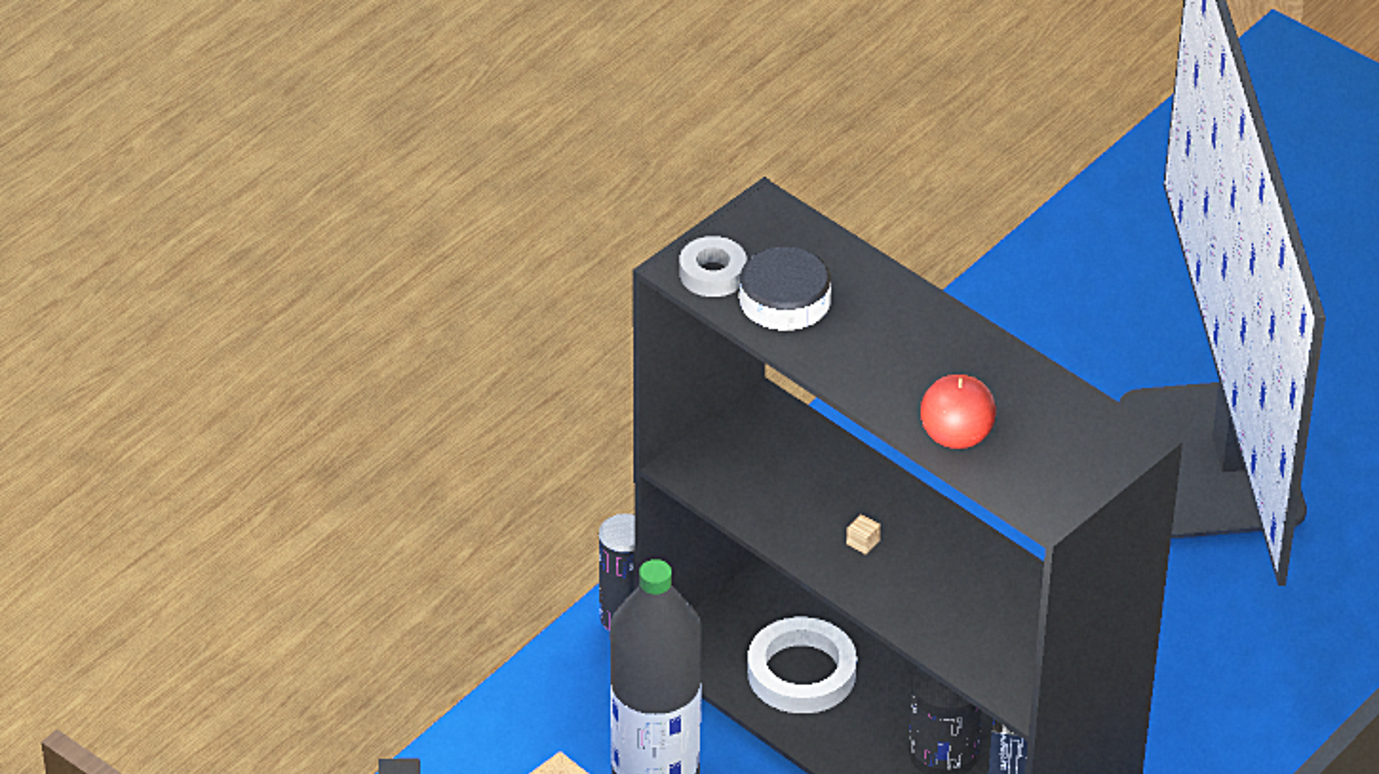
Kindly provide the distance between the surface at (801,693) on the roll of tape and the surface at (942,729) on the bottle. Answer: 0.17 metres.
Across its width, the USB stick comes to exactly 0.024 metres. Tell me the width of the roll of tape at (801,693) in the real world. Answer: 0.11 metres.
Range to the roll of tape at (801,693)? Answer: 4.55 metres.
